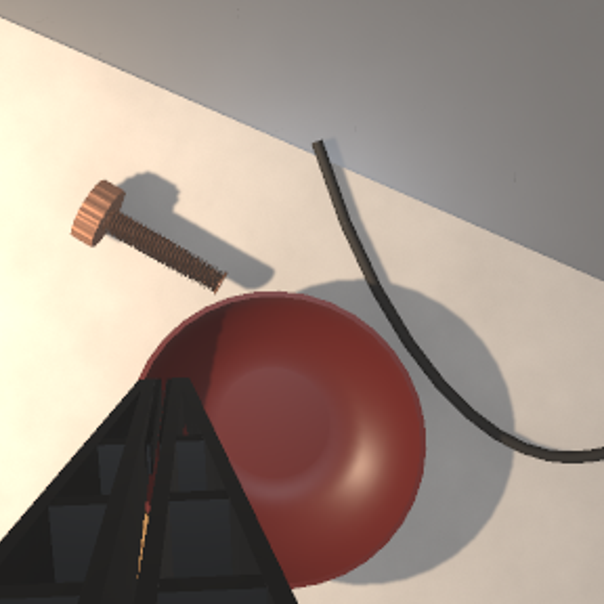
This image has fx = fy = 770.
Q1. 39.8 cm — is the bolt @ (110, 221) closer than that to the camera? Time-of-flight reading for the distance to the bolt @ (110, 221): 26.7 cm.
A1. Yes.

